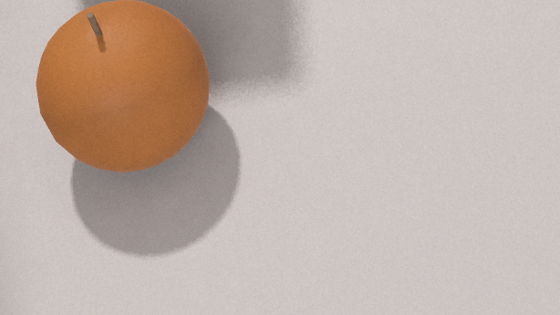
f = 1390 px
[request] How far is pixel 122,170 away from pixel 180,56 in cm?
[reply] 4.7
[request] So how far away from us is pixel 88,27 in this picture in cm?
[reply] 48.5
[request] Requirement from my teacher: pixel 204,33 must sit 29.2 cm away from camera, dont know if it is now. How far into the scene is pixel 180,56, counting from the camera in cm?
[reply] 48.5
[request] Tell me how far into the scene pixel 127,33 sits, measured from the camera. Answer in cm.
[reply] 48.1
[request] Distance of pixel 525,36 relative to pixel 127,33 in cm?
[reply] 14.8
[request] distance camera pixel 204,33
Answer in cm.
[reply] 55.2
